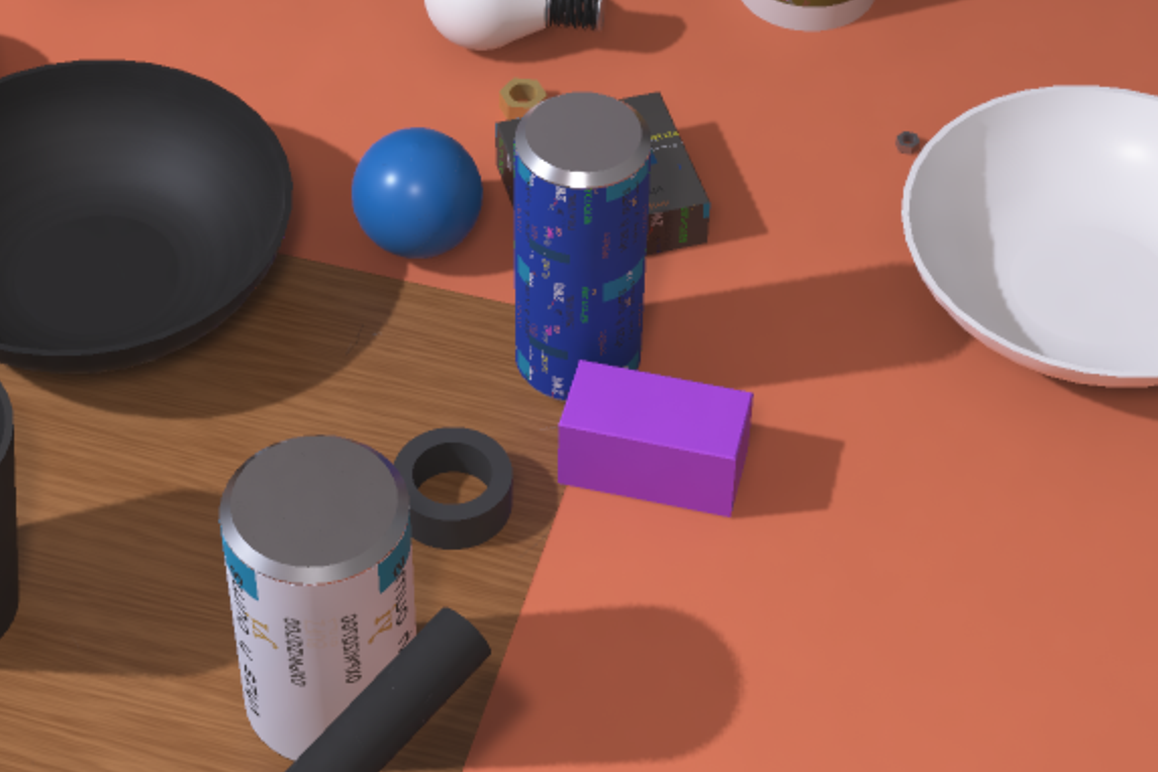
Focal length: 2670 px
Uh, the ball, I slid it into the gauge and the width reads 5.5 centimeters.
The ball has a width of 5.5 centimeters.
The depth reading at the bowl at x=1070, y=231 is 117.7 centimeters.
